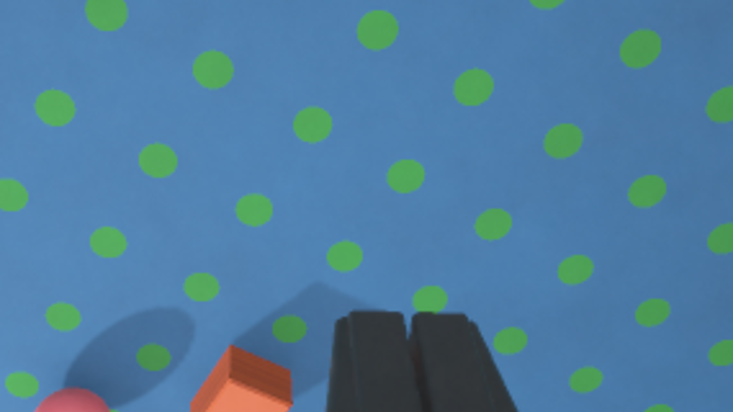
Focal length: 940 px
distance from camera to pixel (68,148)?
roughly 395 mm
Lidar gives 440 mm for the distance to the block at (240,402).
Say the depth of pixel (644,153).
roughly 428 mm
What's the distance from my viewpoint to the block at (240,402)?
440 mm
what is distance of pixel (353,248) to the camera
roughly 437 mm
